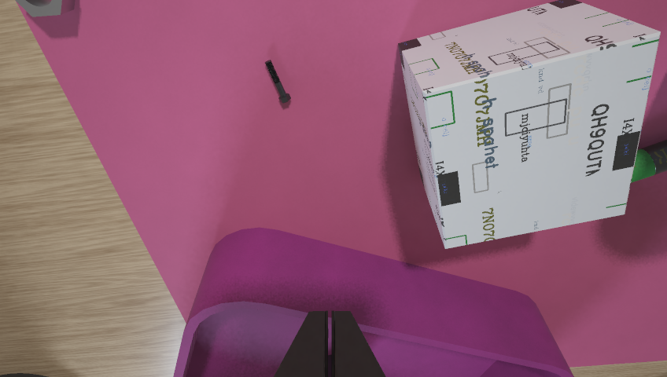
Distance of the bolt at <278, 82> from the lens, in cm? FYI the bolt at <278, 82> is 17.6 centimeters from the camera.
17.6 centimeters
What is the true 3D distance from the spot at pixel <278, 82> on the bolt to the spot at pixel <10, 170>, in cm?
~15.1 centimeters
